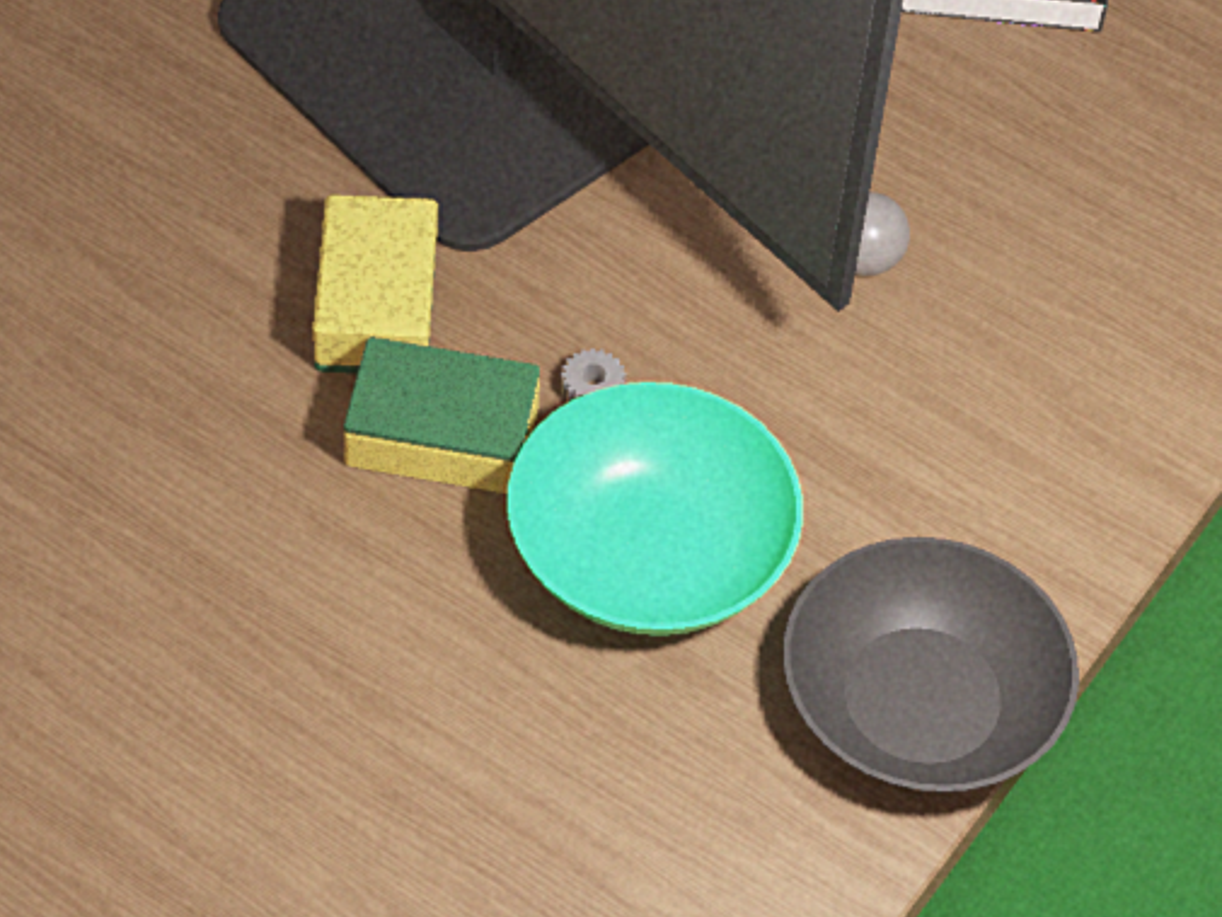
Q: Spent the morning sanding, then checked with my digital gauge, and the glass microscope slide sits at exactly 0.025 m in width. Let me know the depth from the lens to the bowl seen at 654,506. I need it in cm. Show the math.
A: Physical size: about 13.8 cm
Edges: (509, 508), (802, 508)
Size in pixels = 802 - 509 = 293 px
Focal length: about 3400 px
Distance = focal length * physical size / size in pixels = 3400 * 13.8 / 293 = 160.1 cm
